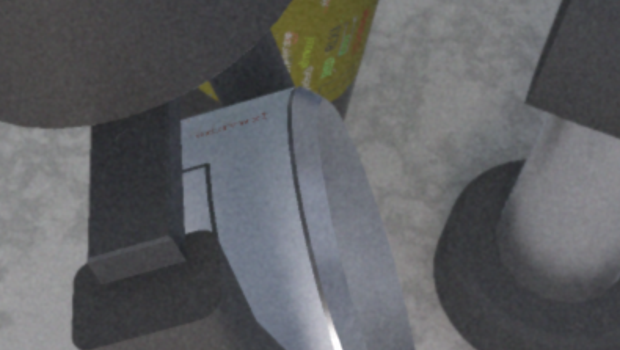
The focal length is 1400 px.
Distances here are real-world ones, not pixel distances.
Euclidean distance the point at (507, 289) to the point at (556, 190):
6.4 cm
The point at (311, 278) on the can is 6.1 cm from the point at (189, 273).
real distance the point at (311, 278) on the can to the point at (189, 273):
6.1 cm
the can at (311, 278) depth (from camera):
25.5 cm
